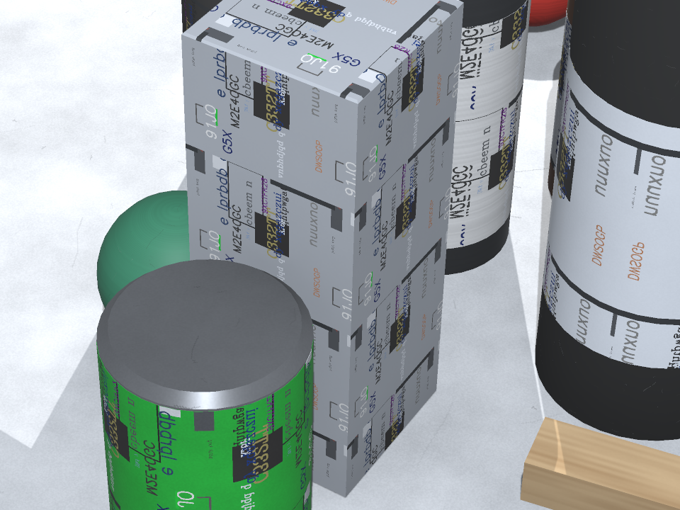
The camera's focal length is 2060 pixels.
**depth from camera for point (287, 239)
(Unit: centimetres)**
Roughly 72.2 cm from the viewpoint.

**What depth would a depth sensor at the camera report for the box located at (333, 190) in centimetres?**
69.5 cm from the camera.

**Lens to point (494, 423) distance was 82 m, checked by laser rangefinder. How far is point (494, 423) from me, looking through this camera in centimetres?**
Roughly 82.1 cm. The 82 m figure must have the wrong number or unit.

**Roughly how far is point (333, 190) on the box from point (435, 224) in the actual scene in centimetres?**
approx 8 cm

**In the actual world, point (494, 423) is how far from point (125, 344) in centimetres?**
About 18.9 cm, straight-line.

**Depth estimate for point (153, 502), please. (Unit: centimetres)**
It's 71.3 cm away.

